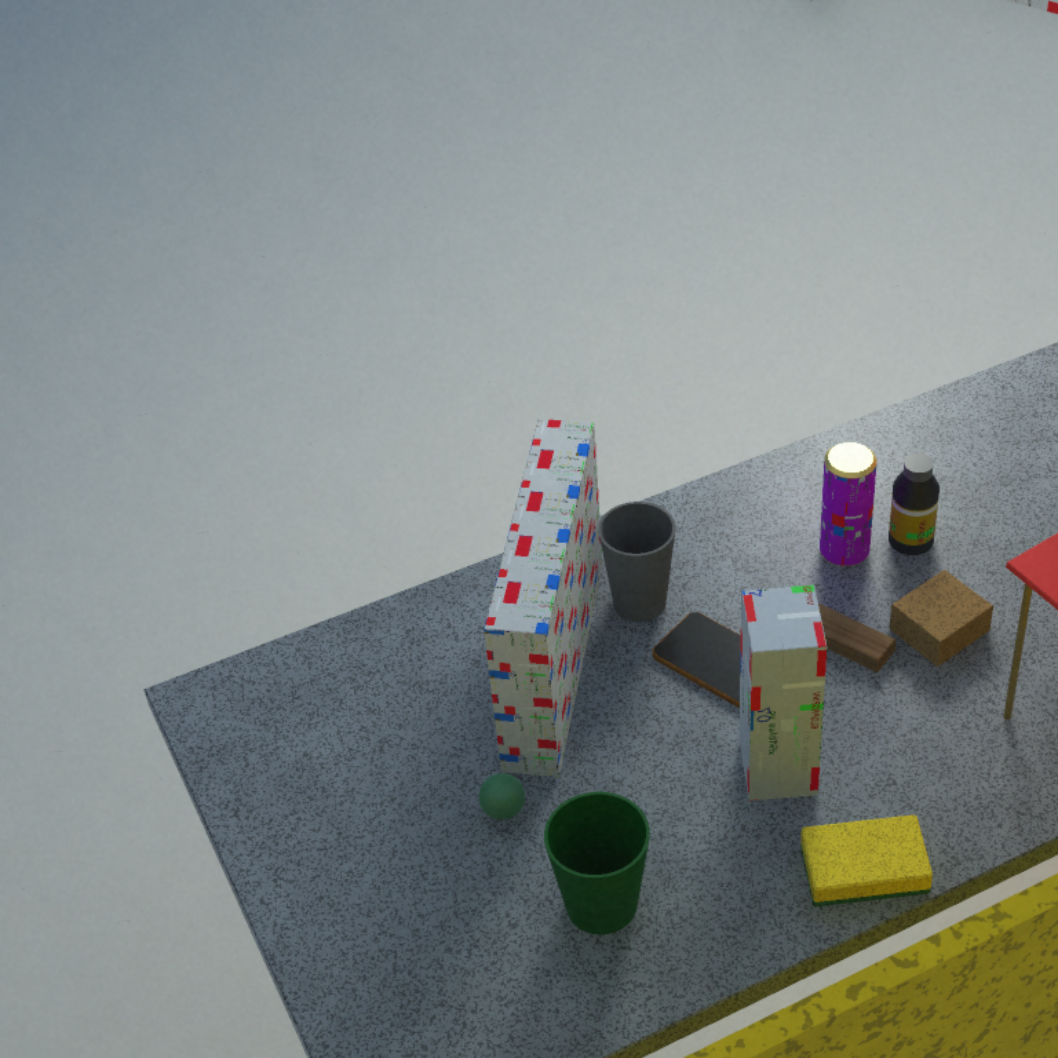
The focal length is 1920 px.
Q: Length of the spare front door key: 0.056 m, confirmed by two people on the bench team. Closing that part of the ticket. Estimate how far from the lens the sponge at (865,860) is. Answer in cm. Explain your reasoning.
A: True span: about 11.0 cm
Edges: (804, 867), (926, 853)
Apparent span = sqrt((926 - 804)^2 + (867 - 853)^2) = 123 px
Depth = focal length * true span / apparent span = 1920 * 11.0 / 123 = 171.7 cm
